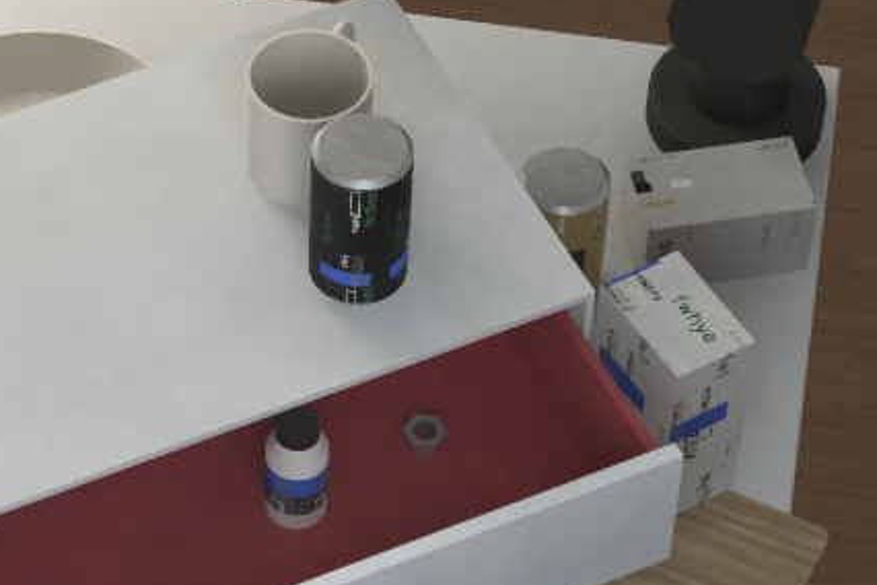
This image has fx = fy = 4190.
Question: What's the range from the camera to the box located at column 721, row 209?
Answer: Around 3.06 metres

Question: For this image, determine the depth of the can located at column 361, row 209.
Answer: Around 2.69 metres

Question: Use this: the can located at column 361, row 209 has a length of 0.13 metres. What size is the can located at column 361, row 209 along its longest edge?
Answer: 0.13 metres

